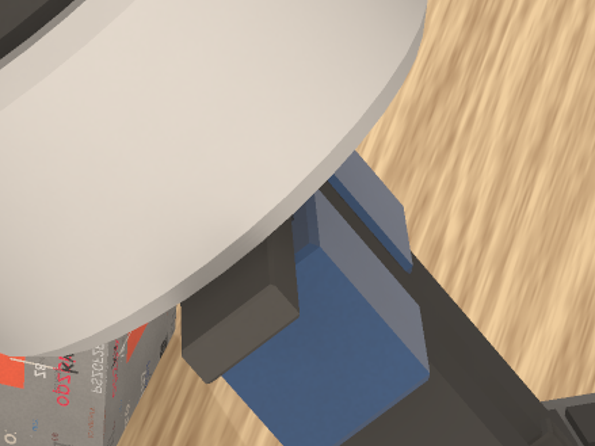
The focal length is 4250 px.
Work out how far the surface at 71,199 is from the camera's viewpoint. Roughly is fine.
Somewhere near 0.56 m.
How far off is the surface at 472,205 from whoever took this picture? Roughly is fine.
Looks like 1.25 m.
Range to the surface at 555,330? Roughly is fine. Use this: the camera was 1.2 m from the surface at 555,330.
1.2 m, going by the figure you gave.
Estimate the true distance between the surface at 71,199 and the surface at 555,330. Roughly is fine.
Straight line: 0.65 m.
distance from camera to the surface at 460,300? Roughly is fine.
It's 1.21 m away.
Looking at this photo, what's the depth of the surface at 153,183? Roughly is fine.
0.55 m.
